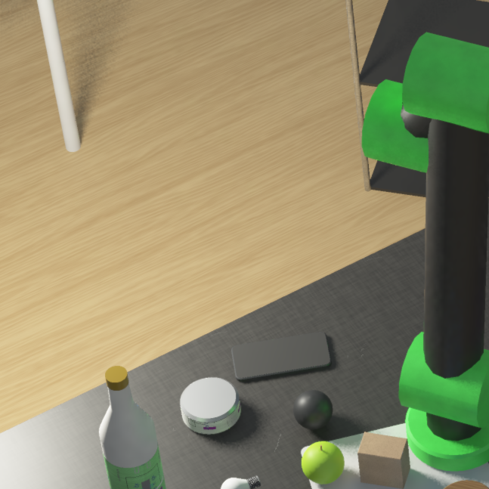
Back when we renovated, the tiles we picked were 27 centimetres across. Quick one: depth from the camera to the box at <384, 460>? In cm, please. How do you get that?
True size ≈ 7.4 cm
Edge pixels: (357, 456), (410, 464)
Size in the image = √((410 − 357)² + (464 − 456)²) = 54 px
Focal length ≈ 3230 px
Distance from the camera = focal length × true size ÷ size in the image = 3230 × 7.4 ÷ 54 = 442.6 cm
